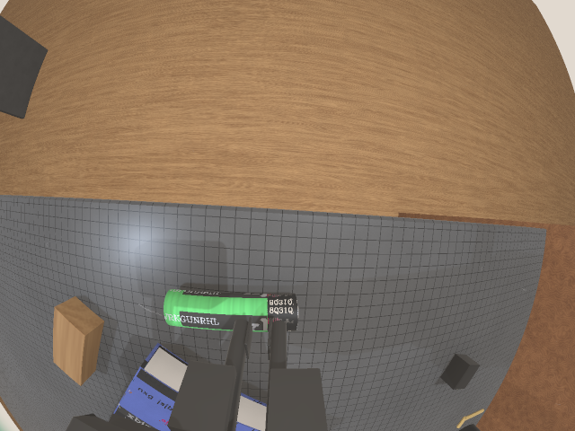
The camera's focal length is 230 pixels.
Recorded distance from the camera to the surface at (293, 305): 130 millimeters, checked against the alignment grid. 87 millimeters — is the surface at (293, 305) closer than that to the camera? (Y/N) N
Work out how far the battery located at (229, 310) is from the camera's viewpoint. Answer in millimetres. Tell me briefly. It's 125 millimeters away.
